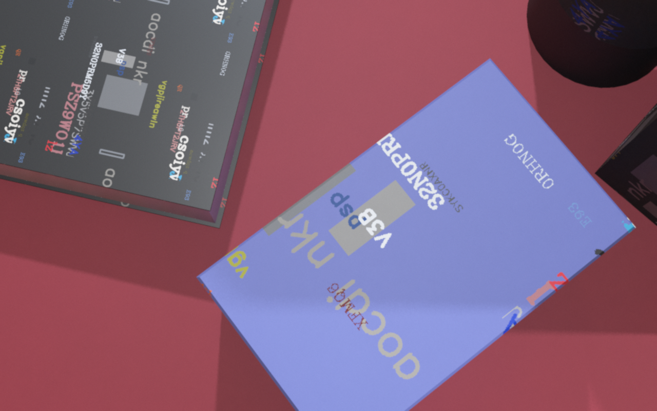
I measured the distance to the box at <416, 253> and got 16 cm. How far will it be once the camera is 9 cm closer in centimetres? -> 7 cm.
